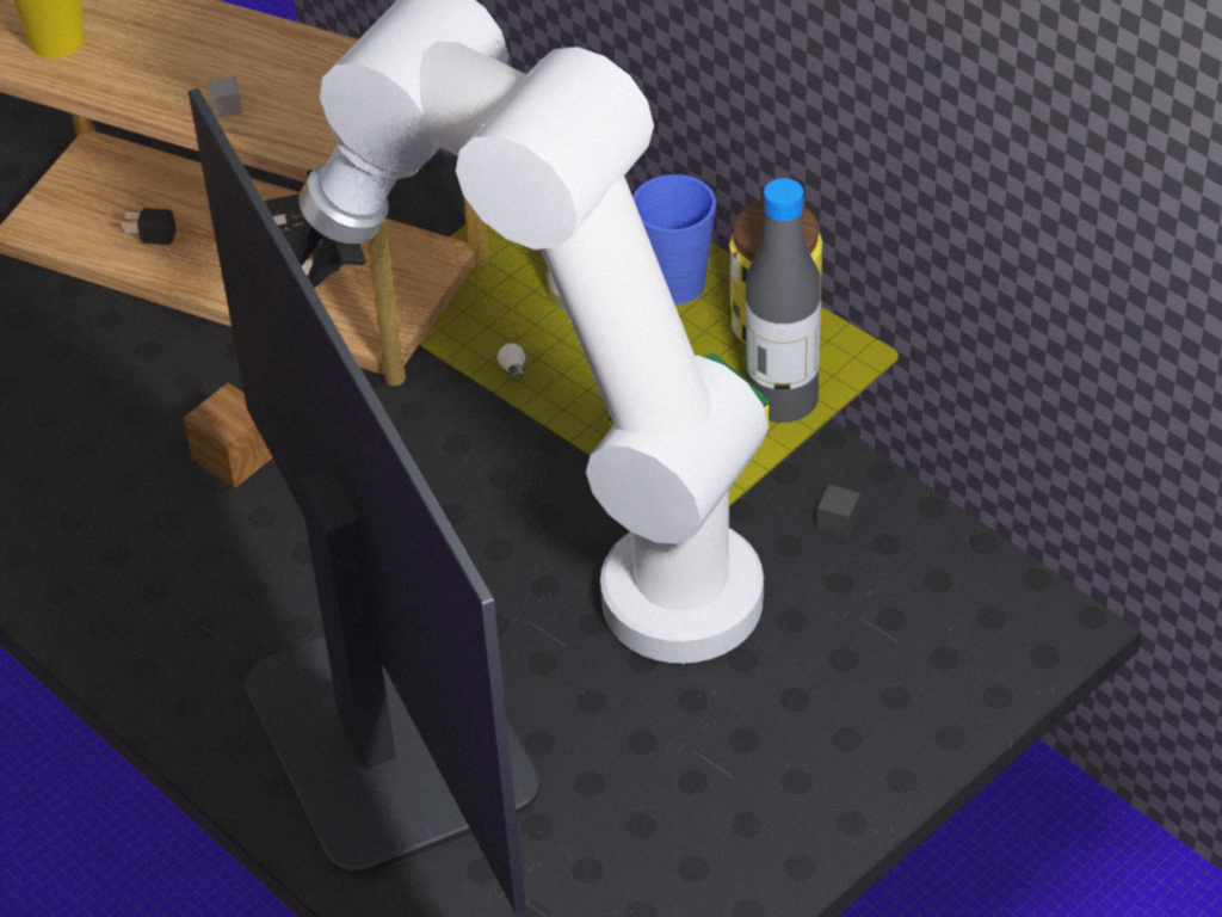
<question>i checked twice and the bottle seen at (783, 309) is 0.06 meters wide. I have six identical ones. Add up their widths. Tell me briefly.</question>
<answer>Going by the figure you gave, it's 0.36 meters.</answer>
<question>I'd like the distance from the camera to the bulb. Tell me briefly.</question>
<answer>2.59 meters from the camera.</answer>
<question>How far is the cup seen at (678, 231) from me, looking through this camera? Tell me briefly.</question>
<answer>That's 2.58 meters.</answer>
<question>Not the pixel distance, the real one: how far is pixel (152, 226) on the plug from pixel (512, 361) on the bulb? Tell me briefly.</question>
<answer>Straight line: 0.37 meters.</answer>
